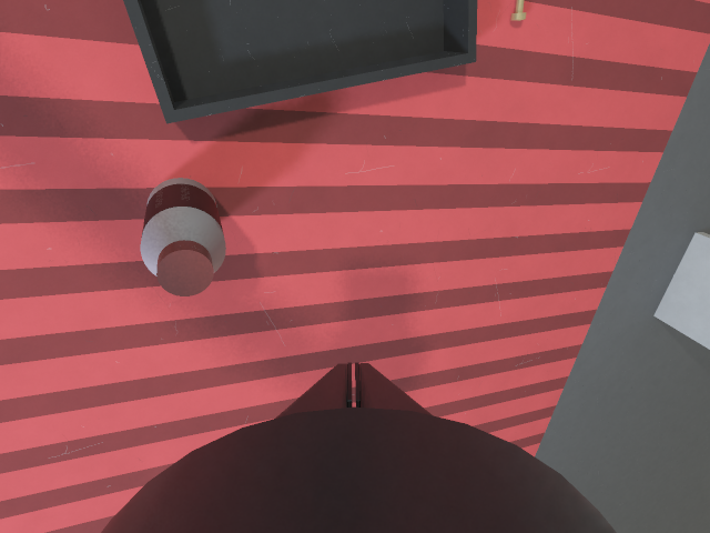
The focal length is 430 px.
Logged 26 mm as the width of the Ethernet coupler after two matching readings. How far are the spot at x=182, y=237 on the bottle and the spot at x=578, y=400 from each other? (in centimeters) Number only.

211.5

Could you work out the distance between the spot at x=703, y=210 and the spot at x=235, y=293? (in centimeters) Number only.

188.8

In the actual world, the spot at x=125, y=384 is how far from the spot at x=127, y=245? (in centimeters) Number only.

13.6

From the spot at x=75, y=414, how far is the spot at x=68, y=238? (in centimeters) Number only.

17

